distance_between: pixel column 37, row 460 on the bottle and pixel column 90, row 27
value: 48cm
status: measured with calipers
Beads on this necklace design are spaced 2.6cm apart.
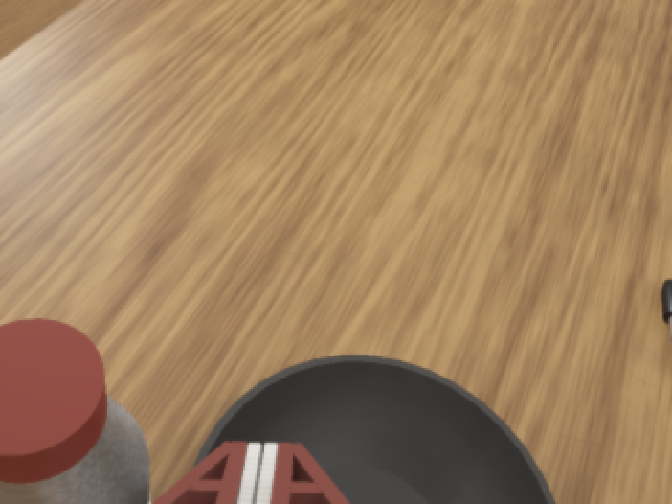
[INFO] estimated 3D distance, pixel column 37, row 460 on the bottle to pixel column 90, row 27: 48cm
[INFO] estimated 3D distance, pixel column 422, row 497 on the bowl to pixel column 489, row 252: 18.3cm
